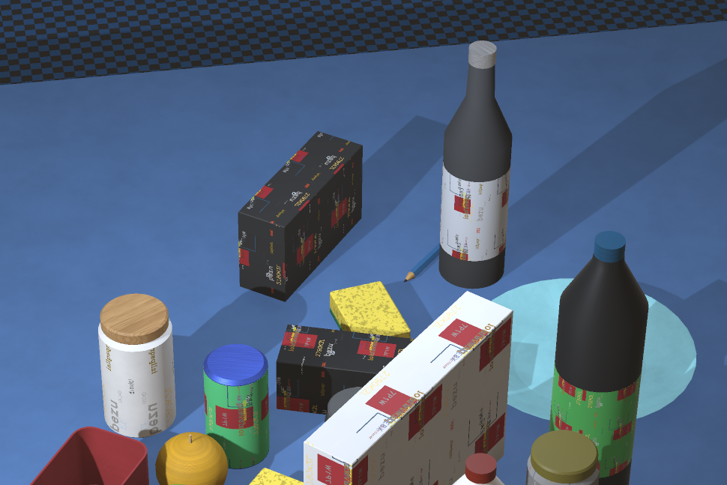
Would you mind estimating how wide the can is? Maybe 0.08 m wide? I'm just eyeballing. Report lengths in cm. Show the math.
Distance ≈ 246.2 cm
Edge pixels: (205, 407), (268, 405)
Size in the image = √((268 − 205)² + (407 − 405)²) = 63 px
Focal length ≈ 2400 px
Real size = distance × size in the image / focal length = 246.2 × 63 / 2400 = 6.5 cm
